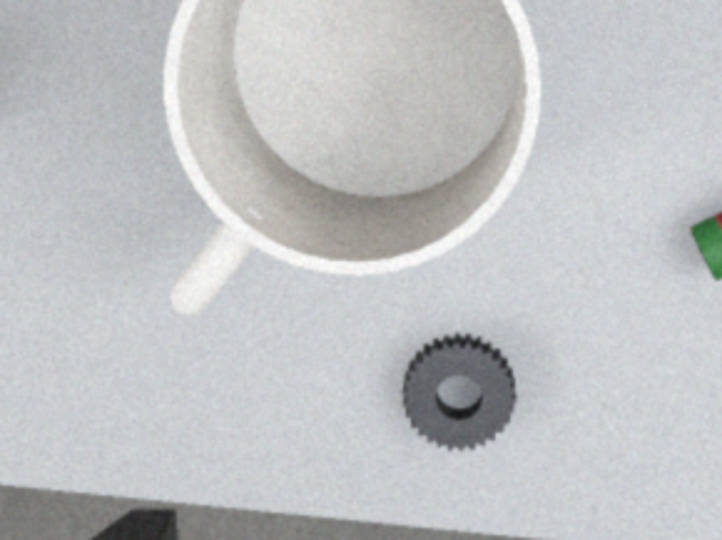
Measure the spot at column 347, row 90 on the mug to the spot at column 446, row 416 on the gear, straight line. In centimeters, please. 10.3 cm.
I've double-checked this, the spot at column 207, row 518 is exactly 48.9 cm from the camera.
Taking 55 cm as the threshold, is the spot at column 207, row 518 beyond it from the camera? No.
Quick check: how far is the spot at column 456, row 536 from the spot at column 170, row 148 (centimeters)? 15.3 cm.
